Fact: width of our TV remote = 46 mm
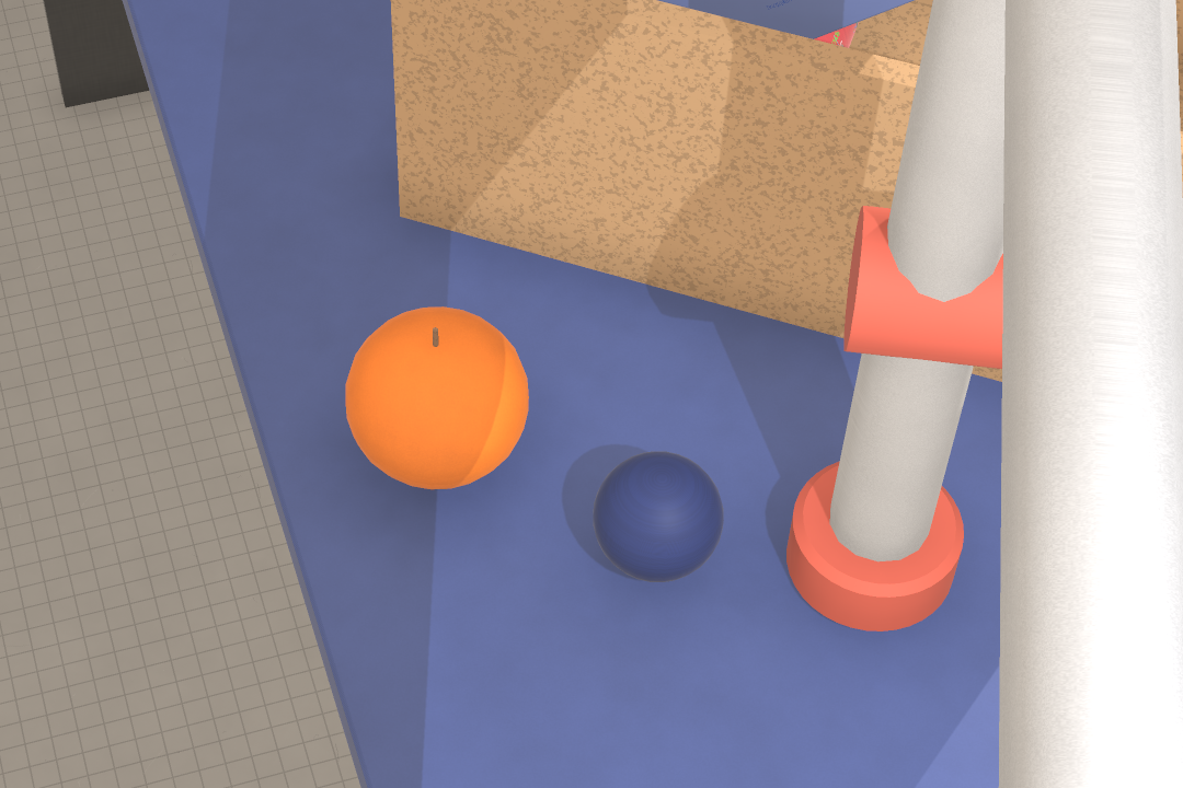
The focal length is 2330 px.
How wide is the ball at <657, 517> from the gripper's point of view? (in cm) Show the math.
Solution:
Depth ≈ 99.4 cm
Edge pixels: (612, 470), (704, 562)
Apparent span = √((704 - 612)² + (562 - 470)²) = 130 px
Actual span = depth · apparent span / focal length = 99.4 · 130 / 2330 = 5.5 cm
